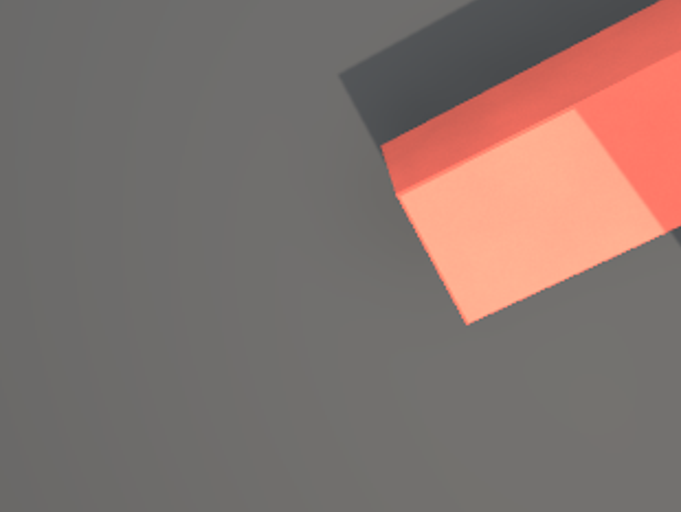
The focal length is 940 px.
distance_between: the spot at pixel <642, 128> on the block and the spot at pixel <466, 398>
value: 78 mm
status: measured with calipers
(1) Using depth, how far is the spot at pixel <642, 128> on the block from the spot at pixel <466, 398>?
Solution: 78 mm
